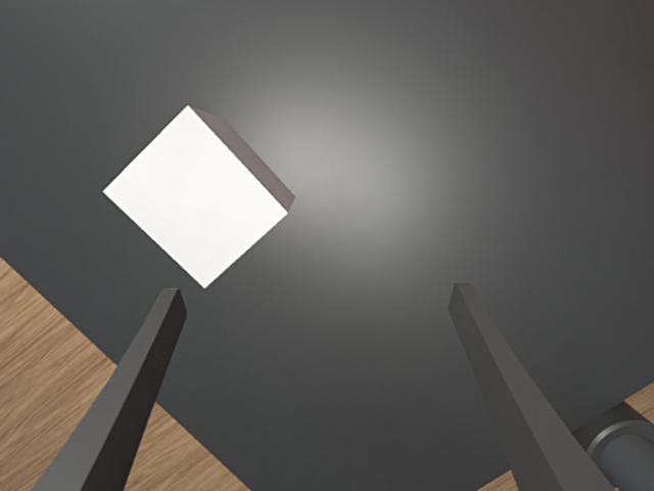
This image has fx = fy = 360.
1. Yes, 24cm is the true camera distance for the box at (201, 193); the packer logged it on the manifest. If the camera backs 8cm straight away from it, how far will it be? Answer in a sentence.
That comes to 32cm.
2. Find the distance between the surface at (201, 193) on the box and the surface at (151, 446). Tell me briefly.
120.3cm
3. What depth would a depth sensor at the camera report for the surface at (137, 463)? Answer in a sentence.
The depth is 114.9cm.
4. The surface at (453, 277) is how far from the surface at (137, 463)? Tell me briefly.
Straight line: 125.2cm.
